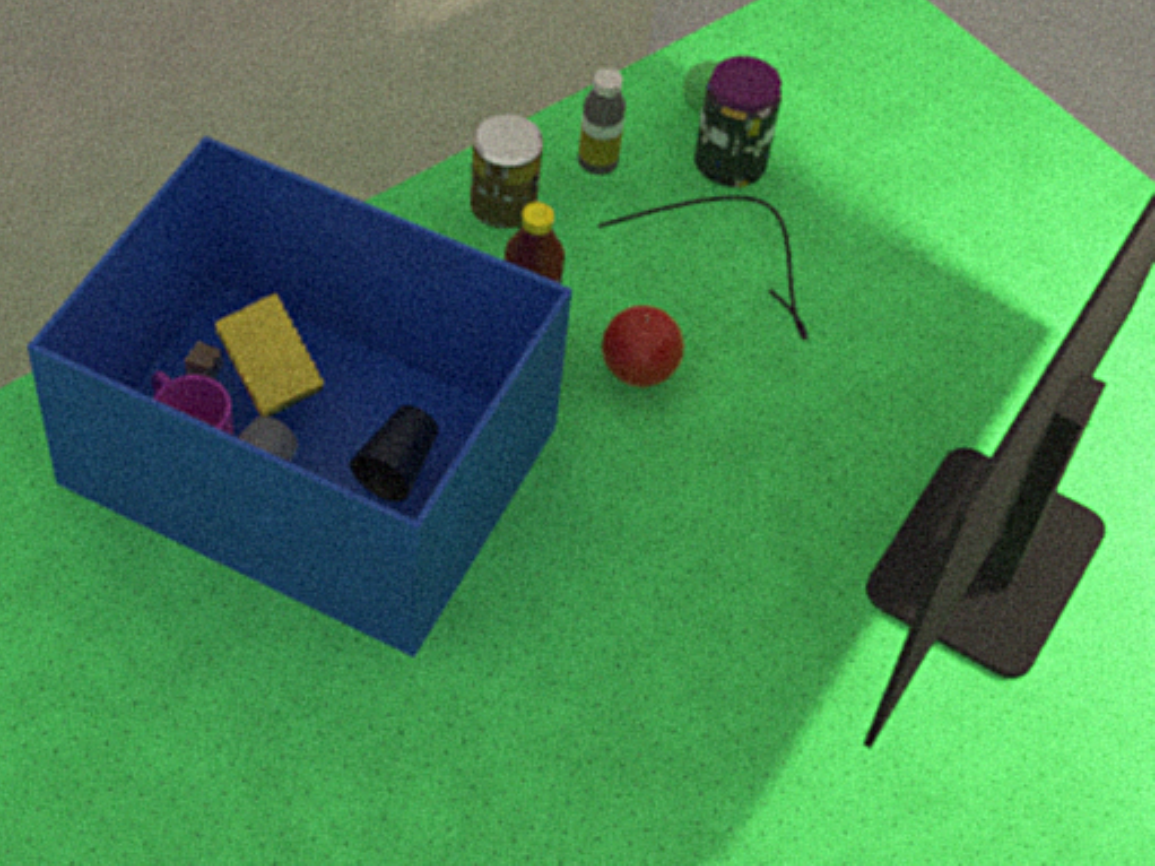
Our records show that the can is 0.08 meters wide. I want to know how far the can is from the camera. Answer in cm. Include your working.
Real size ~ 8.0 cm (given)
Edge pixels: (473, 169), (539, 173)
Size in pixels = sqrt((539 - 473)**2 + (173 - 169)**2) = 66 px
Focal length ~ 2050 px
Distance from the camera = focal length * real size / size in pixels = 2050 * 8.0 / 66 = 248.5 cm
